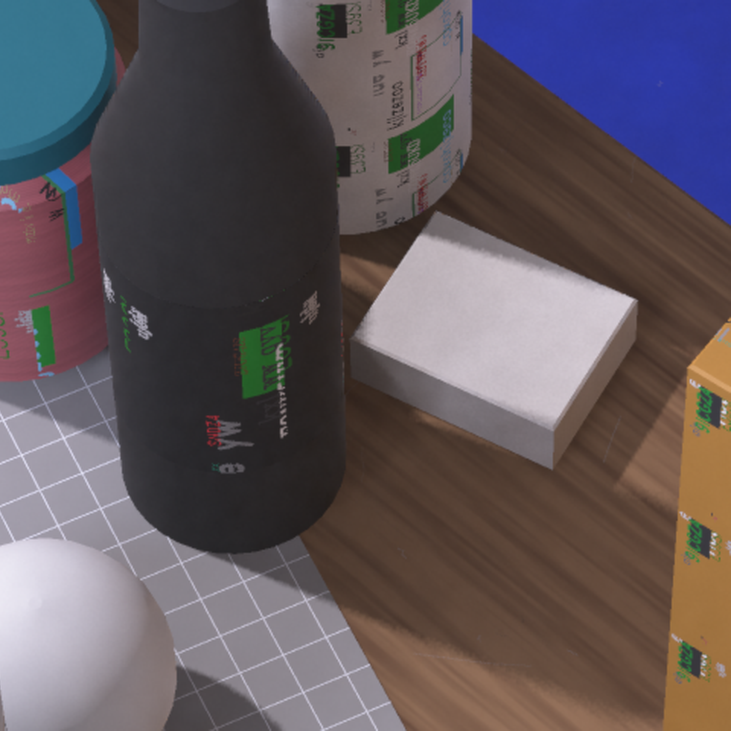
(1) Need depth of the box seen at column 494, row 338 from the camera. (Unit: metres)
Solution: 1.34
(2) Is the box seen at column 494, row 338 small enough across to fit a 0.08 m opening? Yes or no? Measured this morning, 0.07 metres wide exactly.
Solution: yes
